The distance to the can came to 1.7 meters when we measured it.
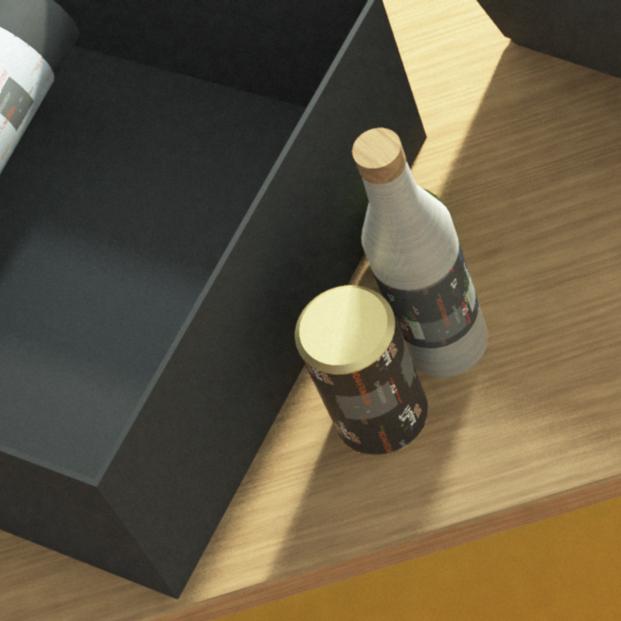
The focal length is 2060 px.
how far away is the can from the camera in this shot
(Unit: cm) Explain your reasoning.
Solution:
Depth = 170.0 cm, as given
So the depth is 170.0 cm.
